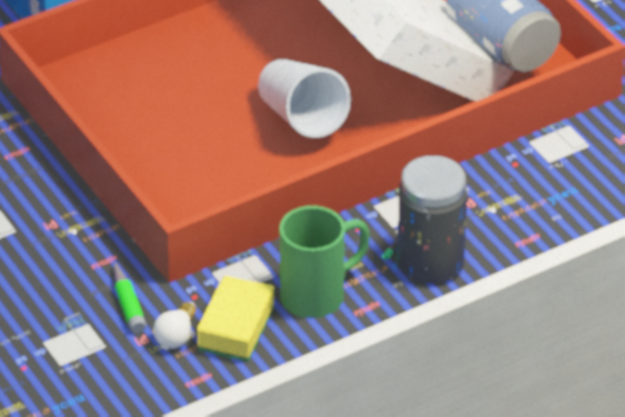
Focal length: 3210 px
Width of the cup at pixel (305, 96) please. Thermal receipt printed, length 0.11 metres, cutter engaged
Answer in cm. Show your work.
Distance from the camera ≈ 364.5 cm
Endpoints: (273, 63), (340, 122)
Span in the image = √((340 - 273)² + (122 - 63)²) = 89 px
Actual span = distance from the camera × span in the image / focal length = 364.5 × 89 / 3210 = 10.1 cm
